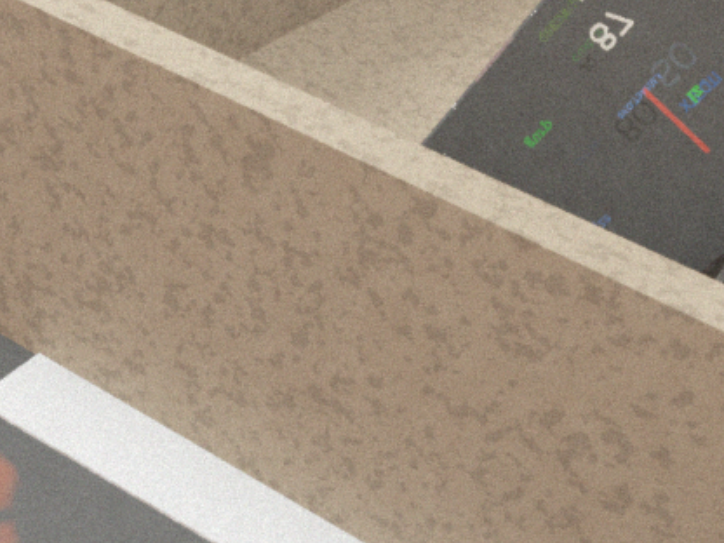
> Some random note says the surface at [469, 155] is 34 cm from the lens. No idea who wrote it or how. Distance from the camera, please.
24.8 cm.
